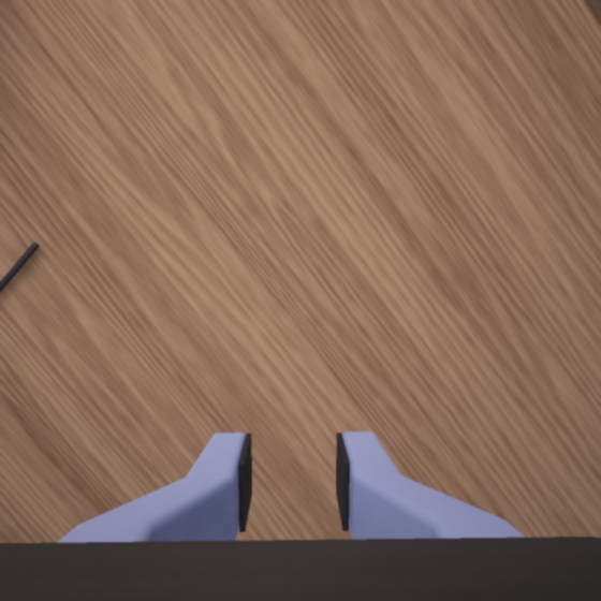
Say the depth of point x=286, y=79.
about 0.188 metres
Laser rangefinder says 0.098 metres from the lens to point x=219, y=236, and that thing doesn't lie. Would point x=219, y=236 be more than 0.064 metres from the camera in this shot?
yes
